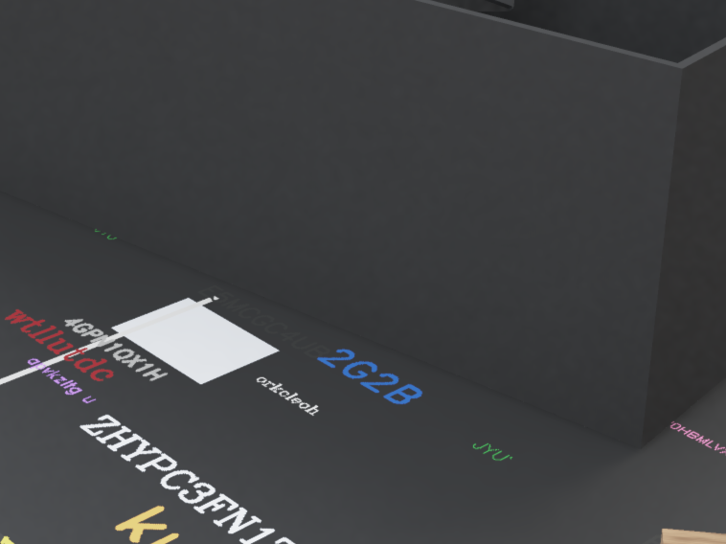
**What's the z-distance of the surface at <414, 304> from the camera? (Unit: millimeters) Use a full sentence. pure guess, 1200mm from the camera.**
The surface at <414, 304> is at a depth of 761mm.

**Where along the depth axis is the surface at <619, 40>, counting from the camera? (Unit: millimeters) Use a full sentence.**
Along the camera's viewing axis, the surface at <619, 40> is 1111mm out.

